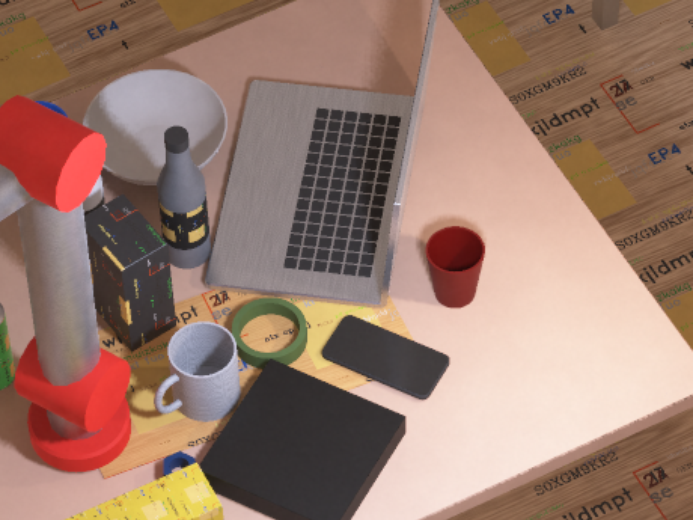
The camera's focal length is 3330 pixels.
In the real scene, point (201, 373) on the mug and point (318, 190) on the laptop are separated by 0.31 m, point to point.
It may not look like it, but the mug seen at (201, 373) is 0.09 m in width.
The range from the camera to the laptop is 4.35 m.
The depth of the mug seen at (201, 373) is 4.2 m.
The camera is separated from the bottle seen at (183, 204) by 4.2 m.
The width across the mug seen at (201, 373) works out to 0.09 m.
